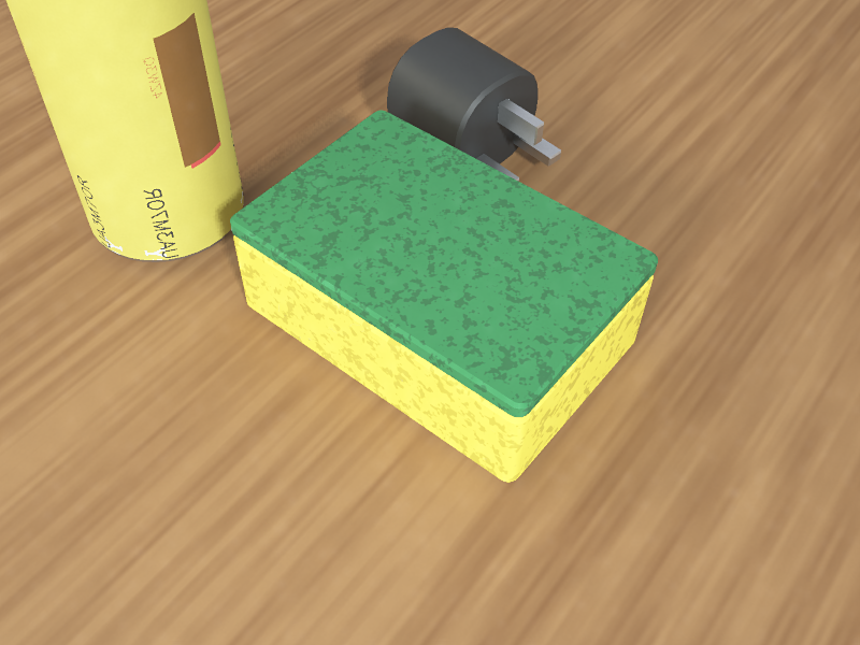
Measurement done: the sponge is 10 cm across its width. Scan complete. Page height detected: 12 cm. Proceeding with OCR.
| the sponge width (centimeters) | 10 |
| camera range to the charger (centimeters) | 41 |
